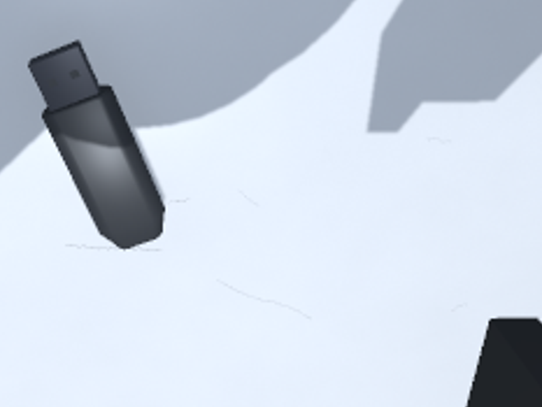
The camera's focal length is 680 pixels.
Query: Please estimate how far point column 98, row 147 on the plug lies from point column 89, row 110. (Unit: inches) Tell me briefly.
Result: approx 0.4 inches
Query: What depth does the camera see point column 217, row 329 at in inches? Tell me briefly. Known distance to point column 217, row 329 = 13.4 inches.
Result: The camera is 13.4 inches from point column 217, row 329.
